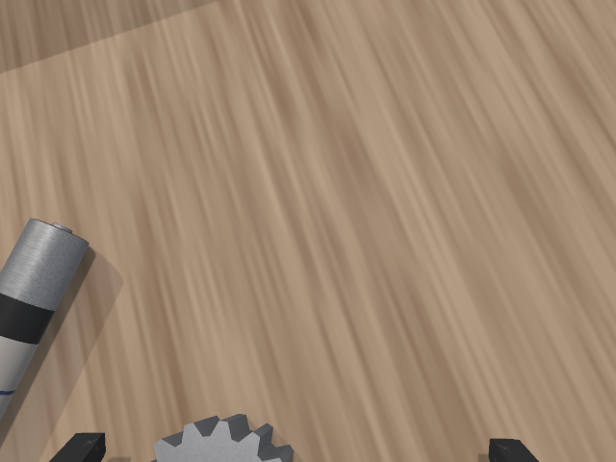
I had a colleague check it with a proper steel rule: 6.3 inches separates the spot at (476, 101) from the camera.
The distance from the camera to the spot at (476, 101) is 6.3 inches.
